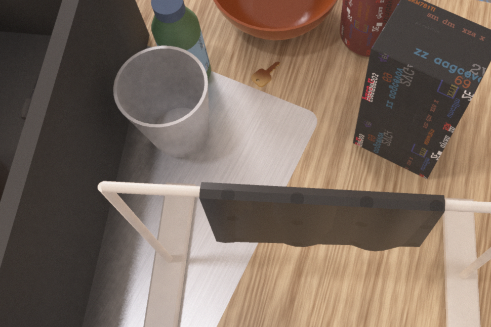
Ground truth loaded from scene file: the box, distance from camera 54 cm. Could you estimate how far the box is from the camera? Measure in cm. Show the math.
Distance ≈ 54.0 cm (from the question)
Answer: 54.0 cm
